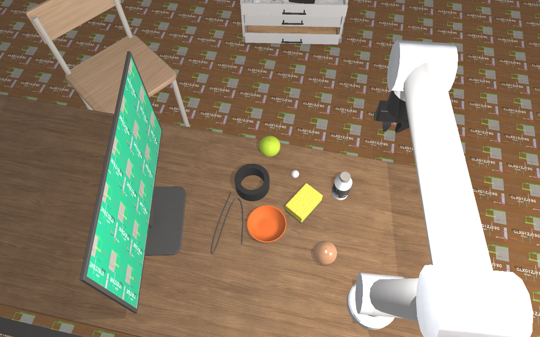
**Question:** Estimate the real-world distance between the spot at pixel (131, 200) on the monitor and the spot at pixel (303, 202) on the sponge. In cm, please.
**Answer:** 49.5 cm.

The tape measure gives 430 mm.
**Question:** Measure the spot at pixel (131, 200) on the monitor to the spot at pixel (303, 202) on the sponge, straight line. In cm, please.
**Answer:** 43 cm.

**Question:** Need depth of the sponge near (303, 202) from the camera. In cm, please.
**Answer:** 107.6 cm.

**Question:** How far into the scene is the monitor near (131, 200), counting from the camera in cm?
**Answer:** 88.3 cm.

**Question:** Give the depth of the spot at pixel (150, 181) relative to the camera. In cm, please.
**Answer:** 102.4 cm.

